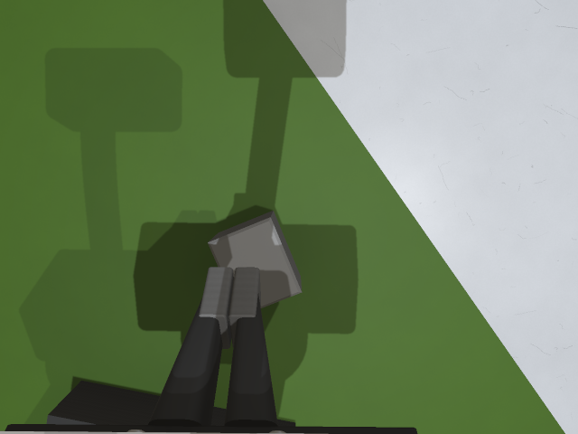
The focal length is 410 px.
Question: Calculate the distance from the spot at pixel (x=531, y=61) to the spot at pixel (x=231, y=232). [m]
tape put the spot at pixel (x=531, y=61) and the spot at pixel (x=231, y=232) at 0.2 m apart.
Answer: 0.2 m

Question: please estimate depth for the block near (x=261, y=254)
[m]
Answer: 0.22 m

